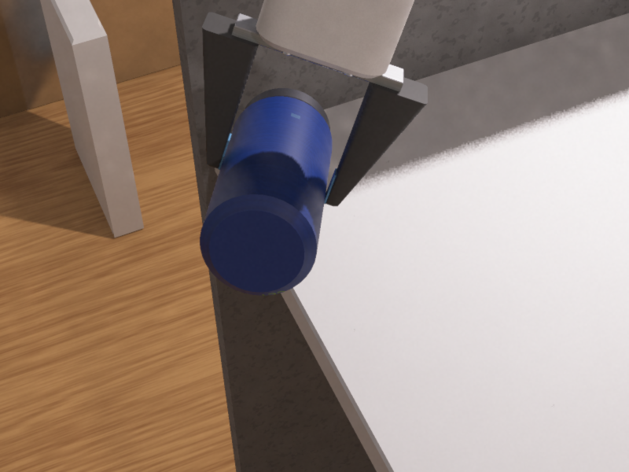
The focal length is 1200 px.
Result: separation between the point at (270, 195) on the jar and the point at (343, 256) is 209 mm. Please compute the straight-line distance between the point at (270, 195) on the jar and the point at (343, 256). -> 209 mm.
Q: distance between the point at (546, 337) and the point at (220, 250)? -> About 252 mm.
